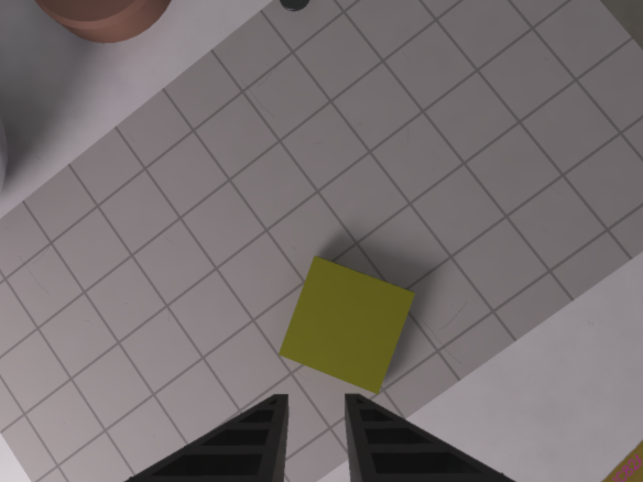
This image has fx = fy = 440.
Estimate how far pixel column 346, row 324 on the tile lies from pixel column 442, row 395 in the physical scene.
It comes to 6.8 cm.
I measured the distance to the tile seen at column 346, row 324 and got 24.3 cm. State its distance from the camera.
That's 24.3 cm.
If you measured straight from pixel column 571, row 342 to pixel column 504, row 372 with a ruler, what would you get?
Straight line: 4 cm.
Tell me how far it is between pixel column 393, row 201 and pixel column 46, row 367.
Straight line: 23.5 cm.
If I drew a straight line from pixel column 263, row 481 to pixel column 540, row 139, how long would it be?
Straight line: 23 cm.
